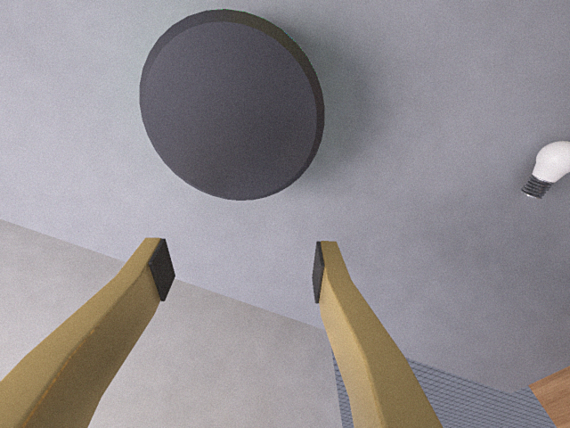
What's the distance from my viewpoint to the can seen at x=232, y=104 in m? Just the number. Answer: 0.12
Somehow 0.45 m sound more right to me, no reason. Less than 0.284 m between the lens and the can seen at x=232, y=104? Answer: Yes
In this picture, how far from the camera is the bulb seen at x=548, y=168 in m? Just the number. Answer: 0.159
